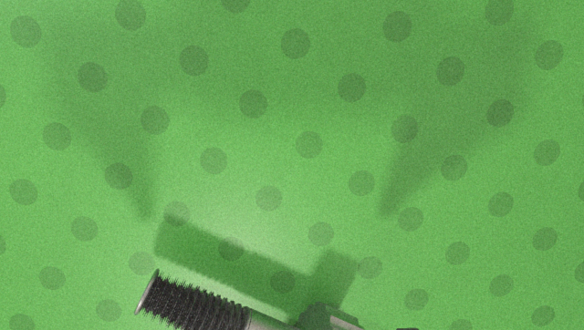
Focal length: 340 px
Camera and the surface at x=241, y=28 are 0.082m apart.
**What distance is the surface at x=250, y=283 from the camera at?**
0.095m.

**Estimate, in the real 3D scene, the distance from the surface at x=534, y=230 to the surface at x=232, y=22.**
0.1m.

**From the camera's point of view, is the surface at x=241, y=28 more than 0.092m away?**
Nope.

